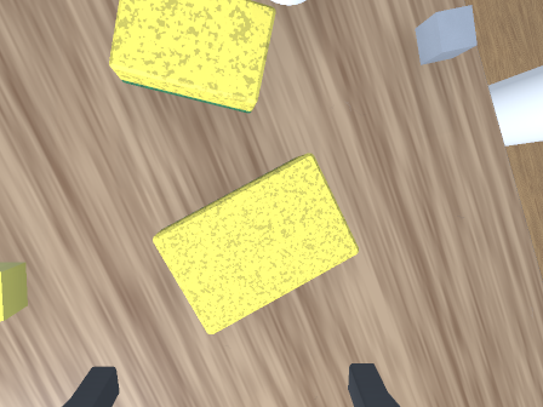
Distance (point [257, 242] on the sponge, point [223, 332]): 81 millimeters
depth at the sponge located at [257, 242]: 228 millimeters
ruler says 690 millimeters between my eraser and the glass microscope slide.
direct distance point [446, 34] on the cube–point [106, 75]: 220 millimeters
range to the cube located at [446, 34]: 252 millimeters
